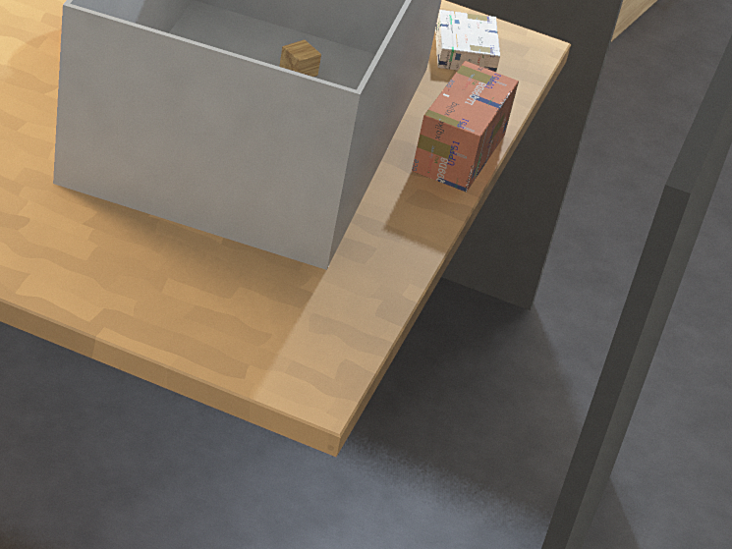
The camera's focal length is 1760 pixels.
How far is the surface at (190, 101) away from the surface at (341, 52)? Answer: 0.41 m
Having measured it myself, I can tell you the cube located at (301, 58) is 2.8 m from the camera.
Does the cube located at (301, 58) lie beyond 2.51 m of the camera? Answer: Yes
